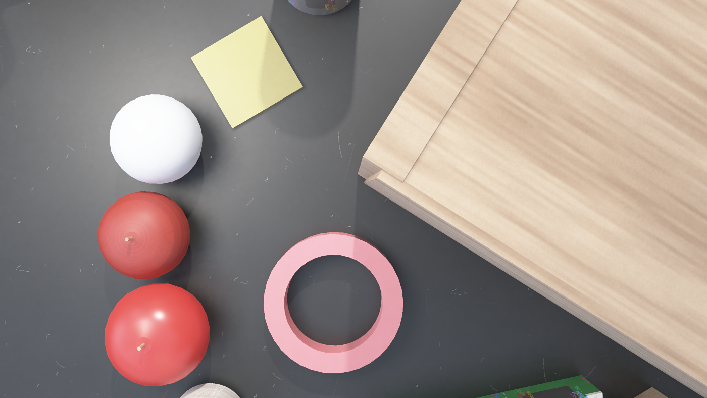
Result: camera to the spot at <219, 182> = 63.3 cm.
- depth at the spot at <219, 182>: 63.3 cm.
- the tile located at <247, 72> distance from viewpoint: 62.7 cm.
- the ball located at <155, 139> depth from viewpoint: 55.4 cm.
